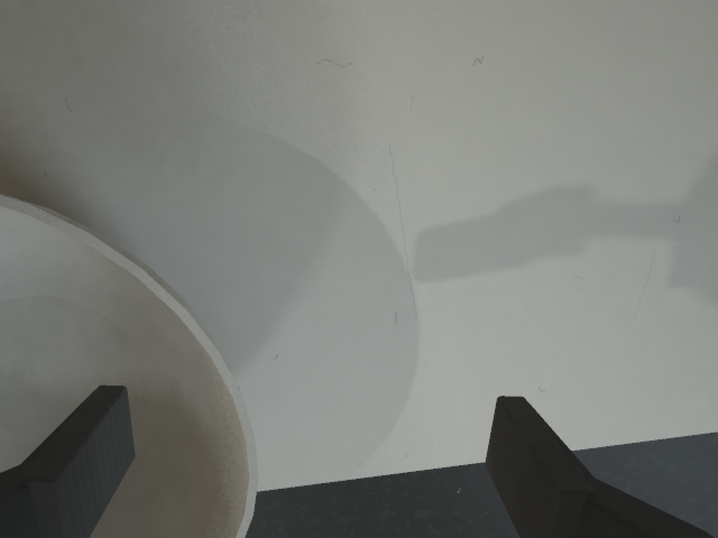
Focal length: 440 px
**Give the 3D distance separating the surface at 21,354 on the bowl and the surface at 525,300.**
21.5 cm

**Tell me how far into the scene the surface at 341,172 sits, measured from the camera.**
16.7 cm

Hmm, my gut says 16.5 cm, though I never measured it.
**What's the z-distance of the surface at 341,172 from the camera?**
16.7 cm

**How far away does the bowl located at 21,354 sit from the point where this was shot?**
17.4 cm

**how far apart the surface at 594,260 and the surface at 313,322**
12 cm

